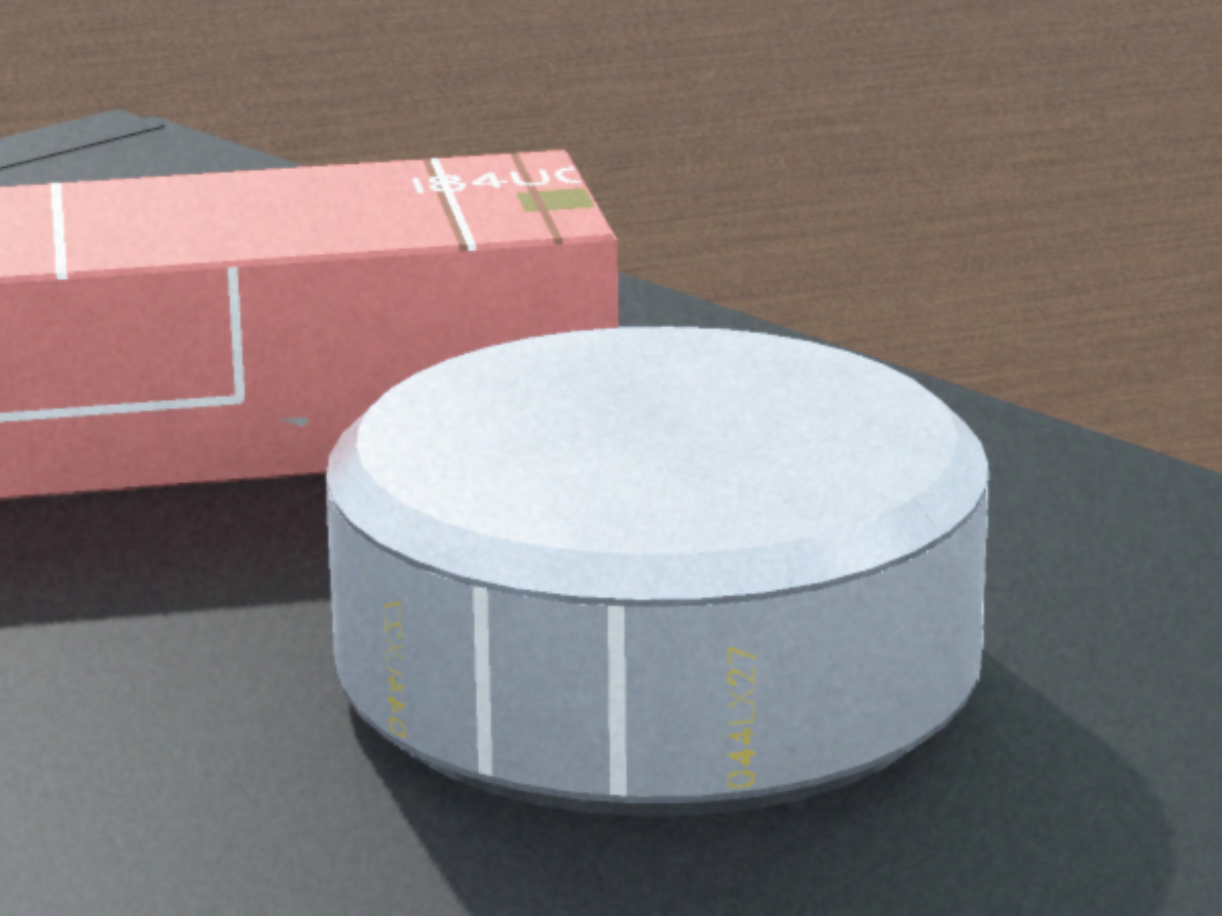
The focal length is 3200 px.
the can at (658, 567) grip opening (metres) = 0.082
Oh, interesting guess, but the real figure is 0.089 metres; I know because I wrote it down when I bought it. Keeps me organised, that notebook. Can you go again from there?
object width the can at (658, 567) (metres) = 0.089
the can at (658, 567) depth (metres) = 0.407
